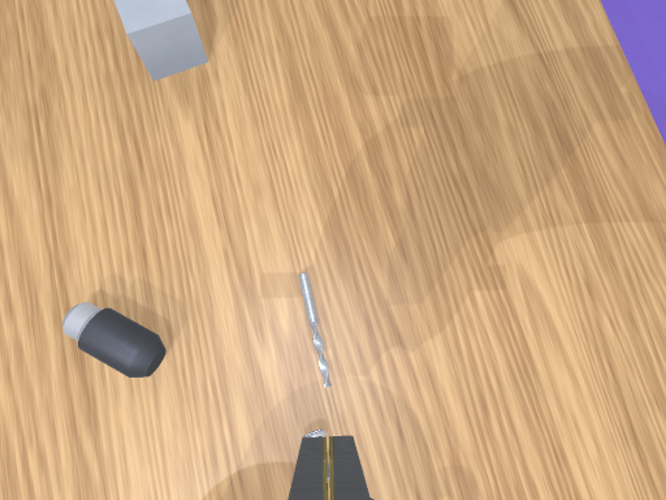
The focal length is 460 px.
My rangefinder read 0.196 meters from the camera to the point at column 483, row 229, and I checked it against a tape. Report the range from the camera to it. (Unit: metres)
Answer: 0.196 meters
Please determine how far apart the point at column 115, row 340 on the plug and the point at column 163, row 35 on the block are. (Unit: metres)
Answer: 0.118 meters
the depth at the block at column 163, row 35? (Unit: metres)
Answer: 0.183 meters
